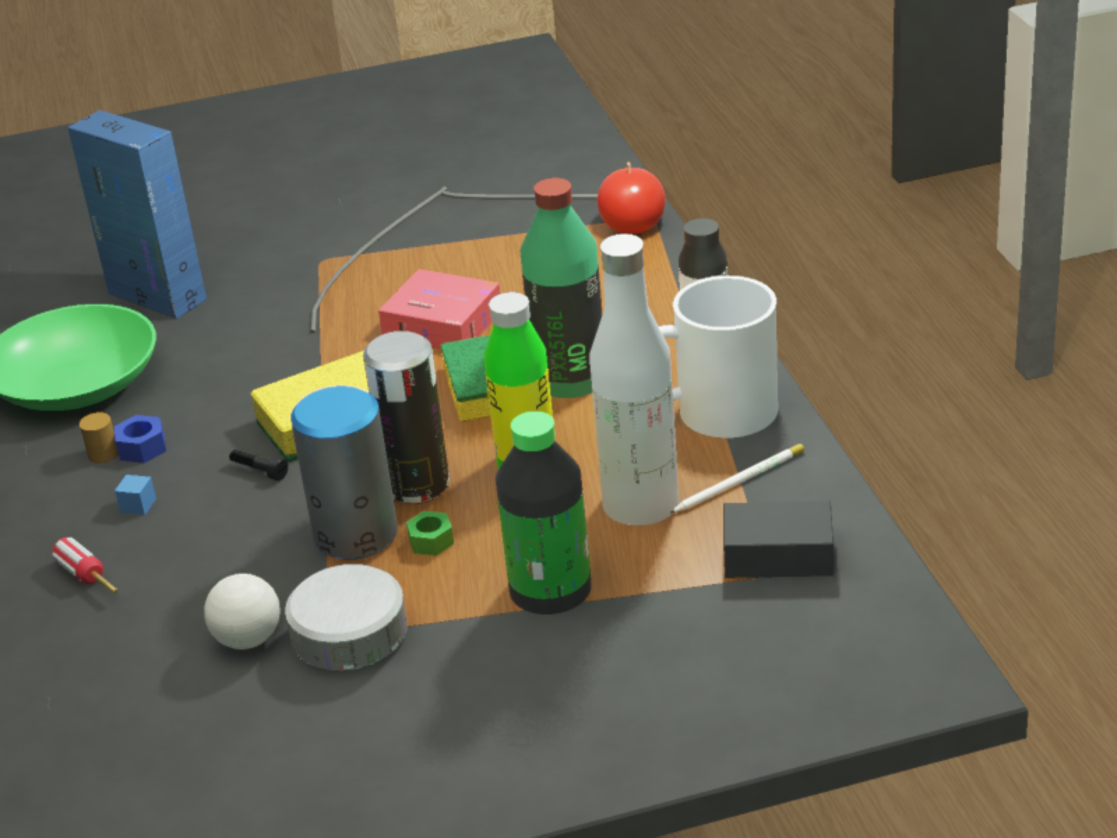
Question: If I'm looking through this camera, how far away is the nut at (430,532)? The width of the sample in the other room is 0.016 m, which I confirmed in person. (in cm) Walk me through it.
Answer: Real span ≈ 3.2 cm
Opposite edges: (410, 536), (451, 529)
Span in pixels = √((451 - 410)² + (536 - 529)²) = 42 px
Focal length ≈ 1970 px
Depth = focal length × real span / span in pixels = 1970 × 3.2 / 42 = 150.1 cm
